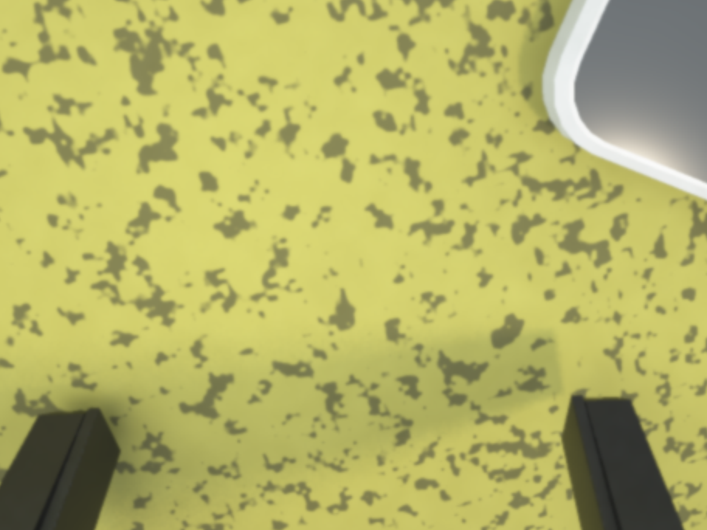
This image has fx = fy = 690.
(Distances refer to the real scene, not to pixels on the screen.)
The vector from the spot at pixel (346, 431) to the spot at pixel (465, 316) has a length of 27 mm.
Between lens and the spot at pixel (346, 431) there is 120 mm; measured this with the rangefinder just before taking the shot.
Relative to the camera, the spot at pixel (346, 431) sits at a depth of 120 mm.
